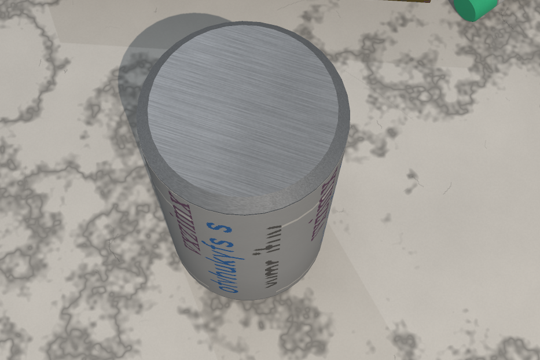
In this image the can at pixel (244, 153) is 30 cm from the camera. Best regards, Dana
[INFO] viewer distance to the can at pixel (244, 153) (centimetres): 30
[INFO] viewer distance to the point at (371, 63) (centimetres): 48.7
